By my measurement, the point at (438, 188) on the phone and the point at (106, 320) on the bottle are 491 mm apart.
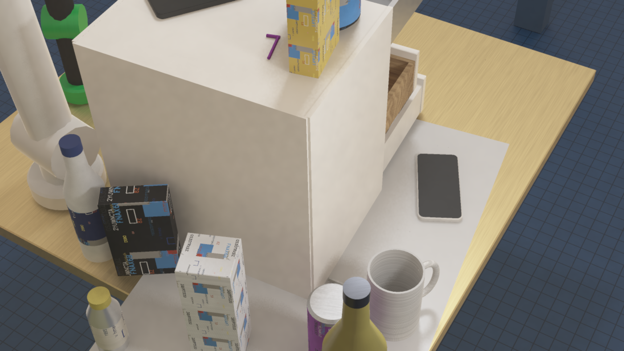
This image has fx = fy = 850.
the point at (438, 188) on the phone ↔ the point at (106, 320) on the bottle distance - 491 mm
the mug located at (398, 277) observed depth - 1044 mm
